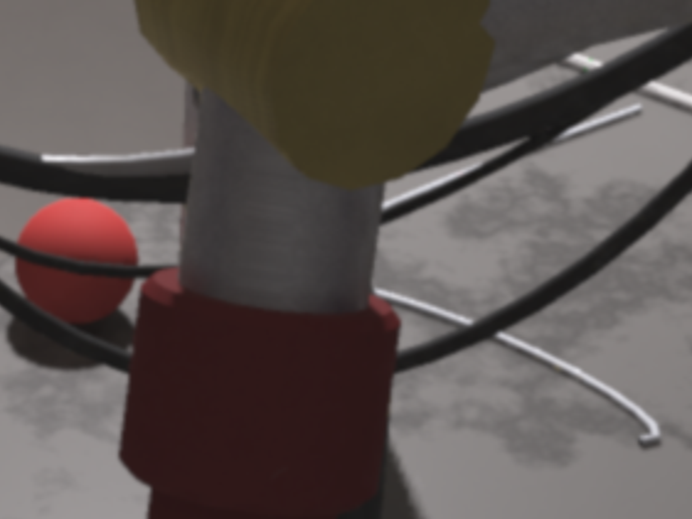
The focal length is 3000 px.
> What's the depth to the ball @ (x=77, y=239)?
1337 millimetres
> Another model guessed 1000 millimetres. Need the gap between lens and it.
1337 millimetres
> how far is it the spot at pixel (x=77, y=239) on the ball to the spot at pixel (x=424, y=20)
638 millimetres
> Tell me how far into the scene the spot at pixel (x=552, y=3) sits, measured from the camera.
728 millimetres
